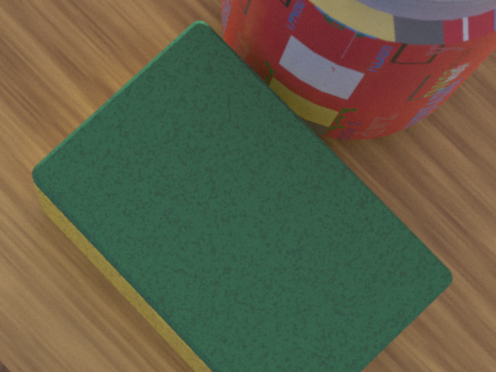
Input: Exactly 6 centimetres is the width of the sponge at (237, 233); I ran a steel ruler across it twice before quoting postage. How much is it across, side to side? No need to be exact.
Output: 6 centimetres
